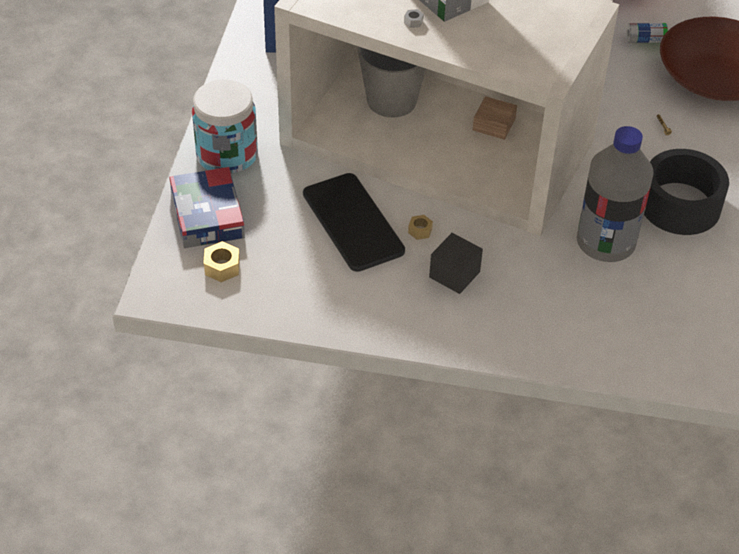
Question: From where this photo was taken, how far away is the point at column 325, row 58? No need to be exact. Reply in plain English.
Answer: The camera depth at the point at column 325, row 58 is 1.8 meters.

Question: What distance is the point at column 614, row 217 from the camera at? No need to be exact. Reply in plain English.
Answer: The camera is separated from the point at column 614, row 217 by 1.6 meters.

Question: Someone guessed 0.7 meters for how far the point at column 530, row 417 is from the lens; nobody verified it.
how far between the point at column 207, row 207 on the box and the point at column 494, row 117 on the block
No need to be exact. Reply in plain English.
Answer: From the point at column 207, row 207 on the box to the point at column 494, row 117 on the block it is 0.4 meters.

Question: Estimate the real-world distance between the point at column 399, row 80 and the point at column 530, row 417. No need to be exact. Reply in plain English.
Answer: The straight-line distance between the point at column 399, row 80 and the point at column 530, row 417 is 0.9 meters.

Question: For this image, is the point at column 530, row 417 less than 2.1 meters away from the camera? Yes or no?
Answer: No

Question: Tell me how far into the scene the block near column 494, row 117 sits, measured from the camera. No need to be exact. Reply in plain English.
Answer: Relative to the camera, the block near column 494, row 117 sits at a depth of 1.7 meters.

